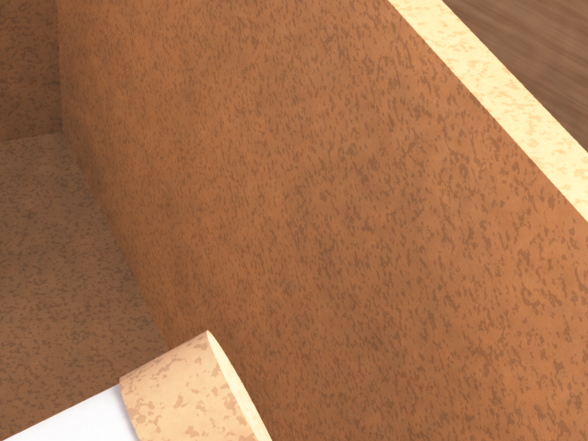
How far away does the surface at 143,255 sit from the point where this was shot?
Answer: Estimated at 521 millimetres.
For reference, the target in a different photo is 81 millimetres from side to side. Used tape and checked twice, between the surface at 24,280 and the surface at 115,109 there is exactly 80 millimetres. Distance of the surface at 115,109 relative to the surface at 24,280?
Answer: No need to estimate: it's 80 millimetres.
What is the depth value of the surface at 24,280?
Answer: That's 564 millimetres.
